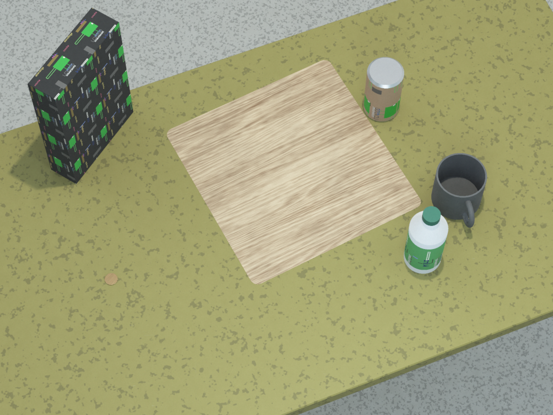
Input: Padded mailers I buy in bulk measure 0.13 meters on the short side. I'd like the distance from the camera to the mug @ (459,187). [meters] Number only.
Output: 2.56
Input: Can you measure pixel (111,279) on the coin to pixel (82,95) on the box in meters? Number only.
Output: 0.32
